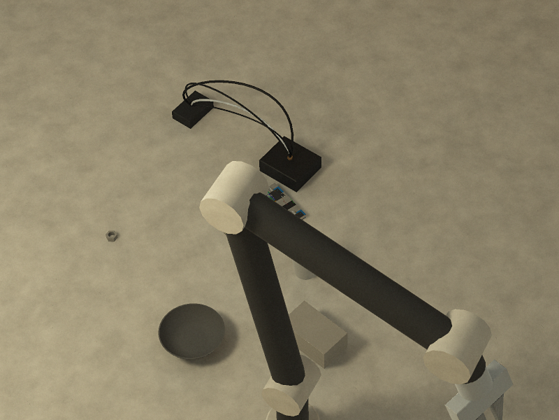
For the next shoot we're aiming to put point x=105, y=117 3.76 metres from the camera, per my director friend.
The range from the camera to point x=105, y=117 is 3.93 metres.
